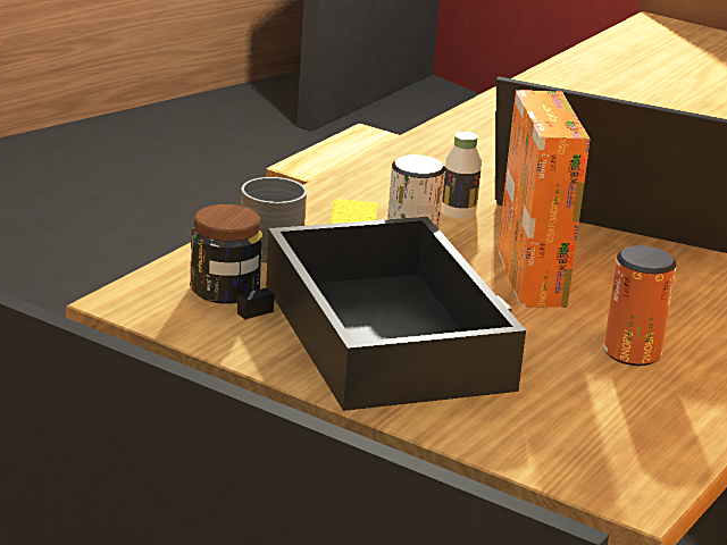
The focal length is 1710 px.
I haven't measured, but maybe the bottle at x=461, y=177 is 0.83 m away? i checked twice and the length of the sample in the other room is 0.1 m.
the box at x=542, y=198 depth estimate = 1.97 m.
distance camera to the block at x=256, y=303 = 1.96 m.
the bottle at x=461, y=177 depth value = 2.23 m.
